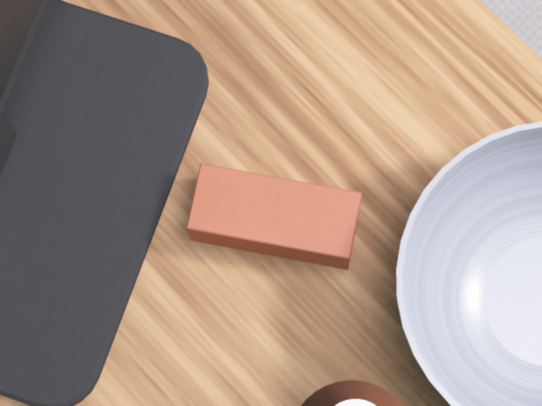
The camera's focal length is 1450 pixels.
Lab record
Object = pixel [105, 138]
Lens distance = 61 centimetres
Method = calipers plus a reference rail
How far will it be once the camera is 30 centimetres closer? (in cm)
31 centimetres
